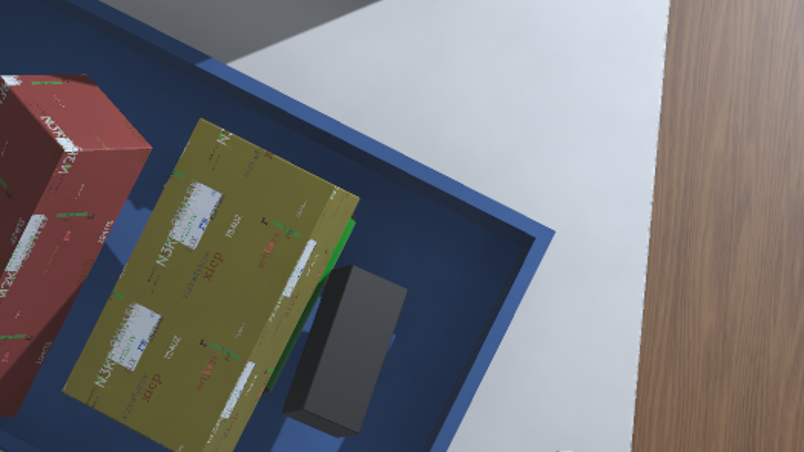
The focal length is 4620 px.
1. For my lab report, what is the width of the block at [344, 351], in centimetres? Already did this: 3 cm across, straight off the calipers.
3 cm
